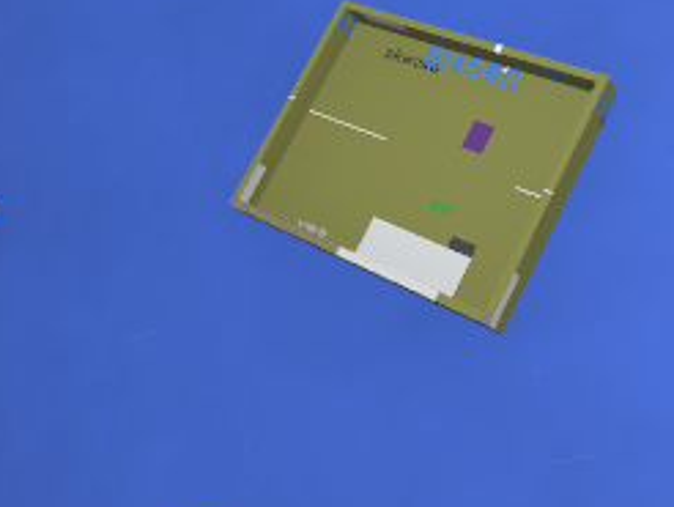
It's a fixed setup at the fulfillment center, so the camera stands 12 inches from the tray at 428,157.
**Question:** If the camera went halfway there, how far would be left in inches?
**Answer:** 6 inches

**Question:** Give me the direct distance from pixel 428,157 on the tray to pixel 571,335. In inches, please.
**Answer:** 3.2 inches

